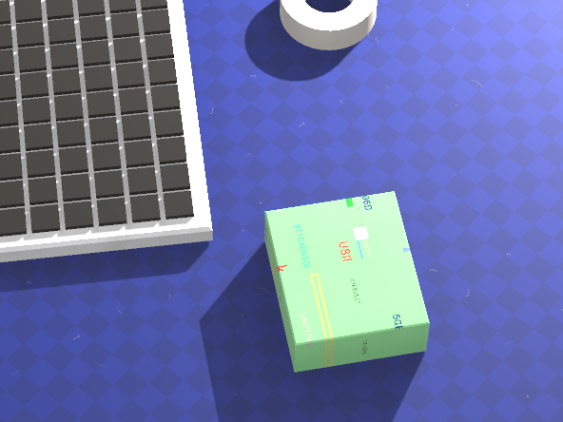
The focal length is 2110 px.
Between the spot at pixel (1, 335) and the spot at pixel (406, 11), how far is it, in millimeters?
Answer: About 326 mm.
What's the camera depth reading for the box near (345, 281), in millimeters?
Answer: About 1154 mm.
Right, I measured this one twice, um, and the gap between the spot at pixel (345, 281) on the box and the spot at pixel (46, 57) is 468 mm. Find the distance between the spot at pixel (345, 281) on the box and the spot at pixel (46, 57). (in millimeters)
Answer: 468 mm.
